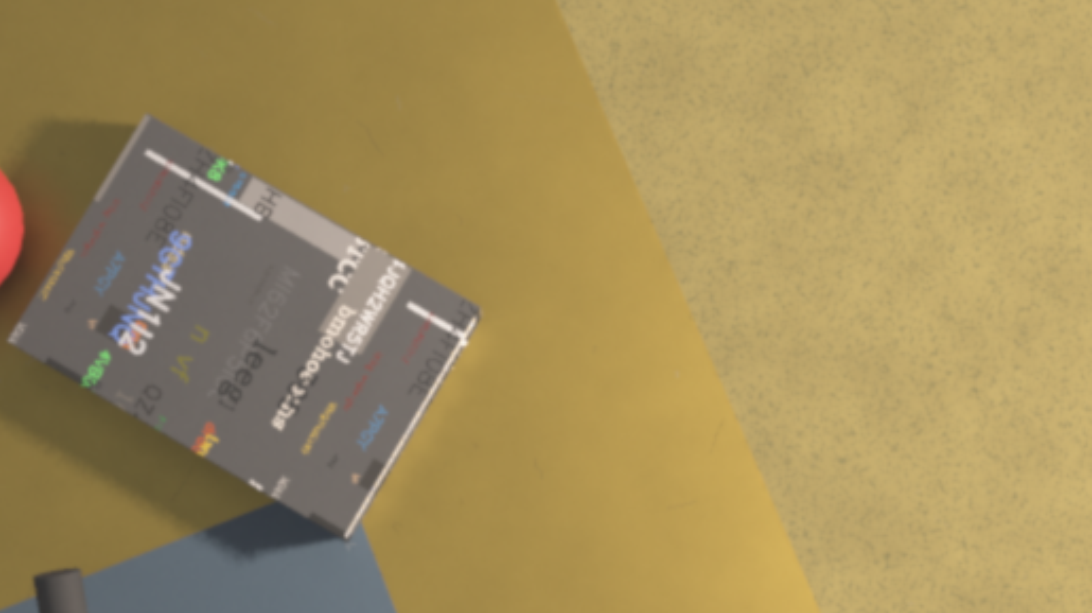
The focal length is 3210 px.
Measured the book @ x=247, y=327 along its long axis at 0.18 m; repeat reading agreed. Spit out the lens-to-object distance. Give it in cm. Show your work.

Actual span = 18.0 cm, as given
Opposite edges: (79, 227), (417, 426)
Span in pixels = √((417 - 79)² + (426 - 227)²) = 392 px
Depth = focal length × actual span / span in pixels = 3210 × 18.0 / 392 = 147.4 cm
